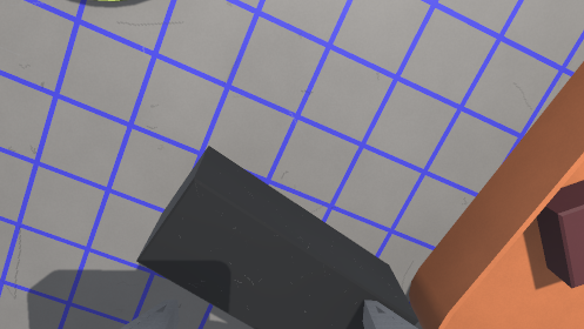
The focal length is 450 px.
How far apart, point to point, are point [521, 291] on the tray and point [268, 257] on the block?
About 134 millimetres

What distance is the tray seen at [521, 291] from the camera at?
About 215 millimetres

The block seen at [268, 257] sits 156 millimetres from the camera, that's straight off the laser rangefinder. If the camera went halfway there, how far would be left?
78 millimetres

